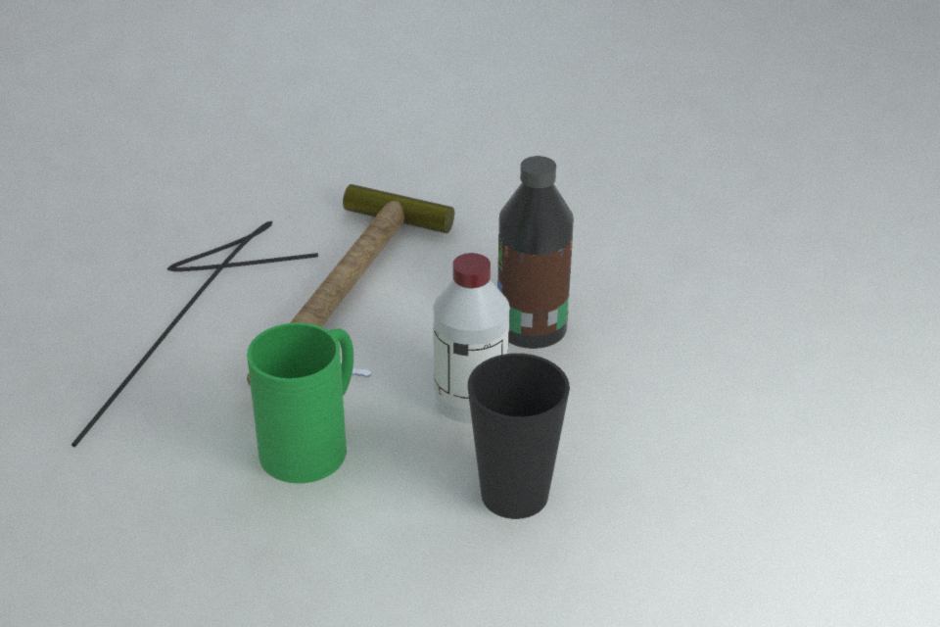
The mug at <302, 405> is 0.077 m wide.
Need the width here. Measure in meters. 0.077
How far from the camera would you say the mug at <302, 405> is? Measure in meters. 1.202
